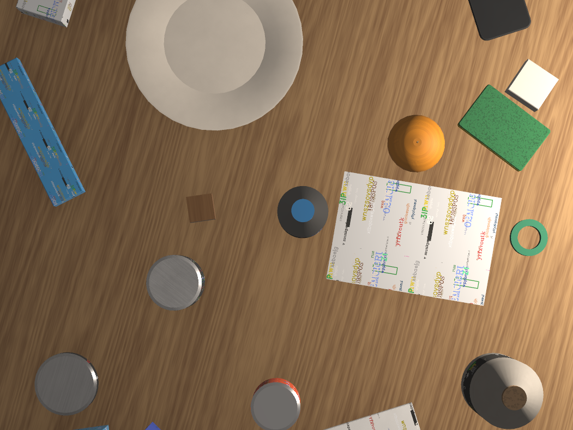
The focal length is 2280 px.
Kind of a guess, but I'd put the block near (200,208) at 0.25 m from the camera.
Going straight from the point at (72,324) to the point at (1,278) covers 0.12 m.
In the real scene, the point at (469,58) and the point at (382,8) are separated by 0.14 m, point to point.
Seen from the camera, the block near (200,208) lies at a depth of 3.11 m.
